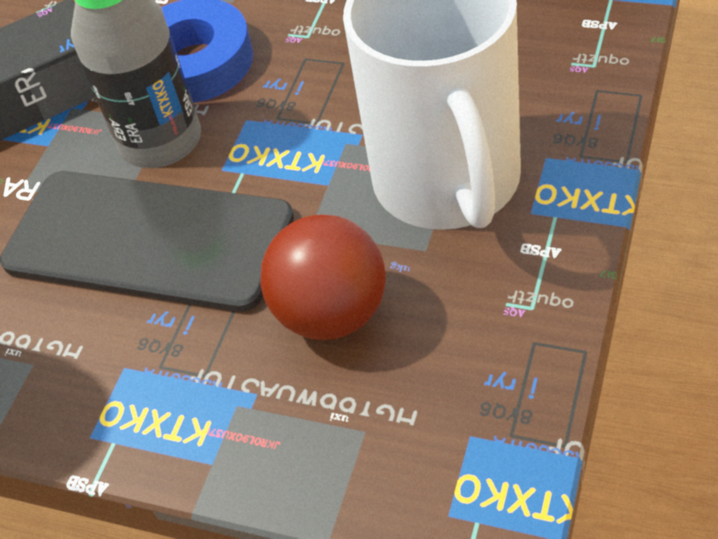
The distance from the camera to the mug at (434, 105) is 496 mm.
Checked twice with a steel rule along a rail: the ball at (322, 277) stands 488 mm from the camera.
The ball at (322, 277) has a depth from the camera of 488 mm.
